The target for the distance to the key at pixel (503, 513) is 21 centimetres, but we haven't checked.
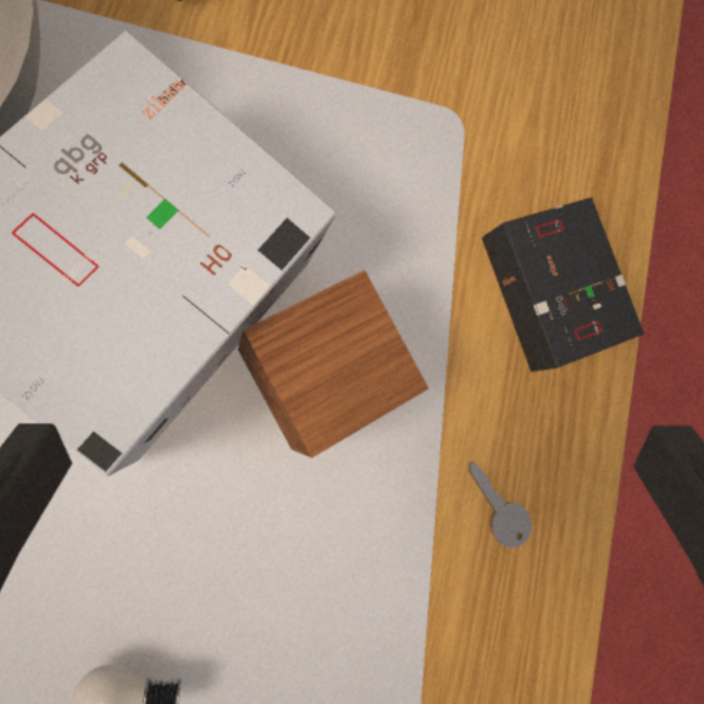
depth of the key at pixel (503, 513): 27.1 centimetres.
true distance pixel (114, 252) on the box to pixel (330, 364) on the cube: 8.9 centimetres.
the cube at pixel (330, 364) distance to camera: 20.1 centimetres.
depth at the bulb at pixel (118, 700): 19.7 centimetres.
